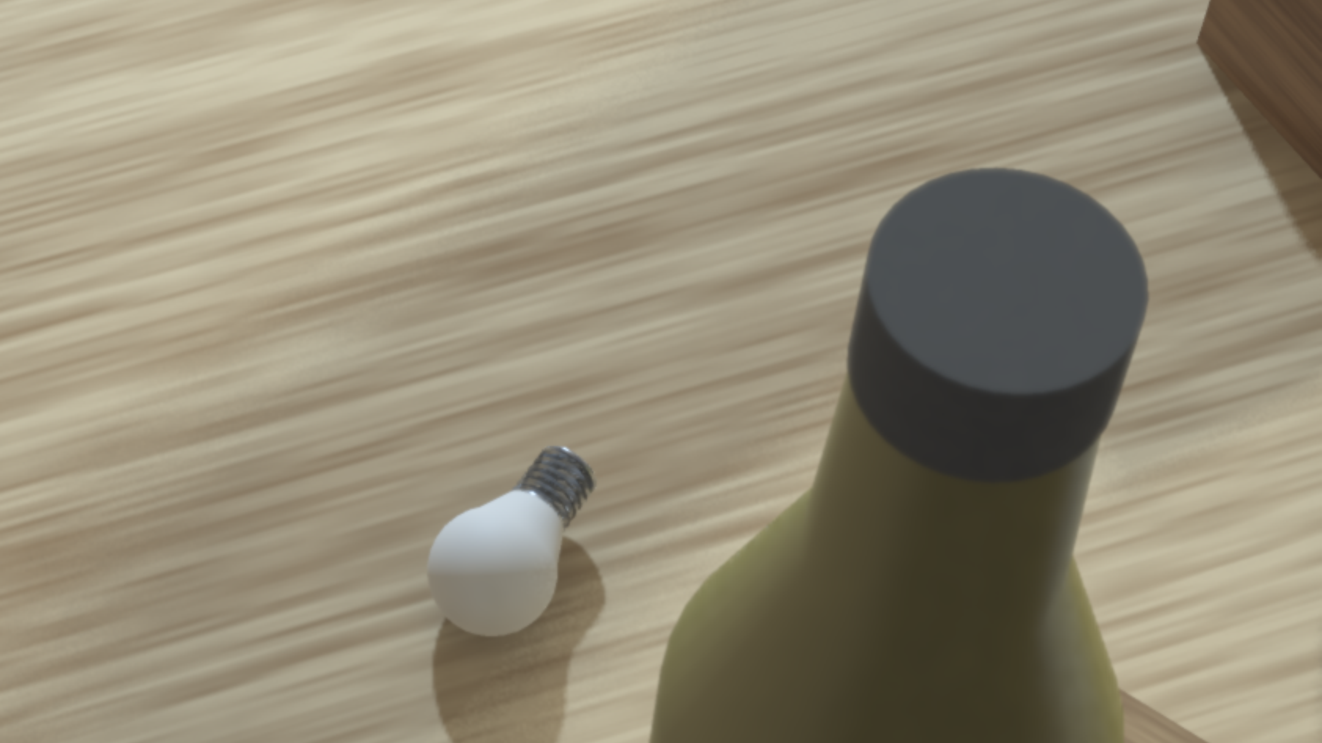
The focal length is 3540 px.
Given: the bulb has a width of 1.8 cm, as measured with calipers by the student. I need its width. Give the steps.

True size ≈ 1.8 cm (your figure)
No estimate is needed, so the answer is 1.8 cm.
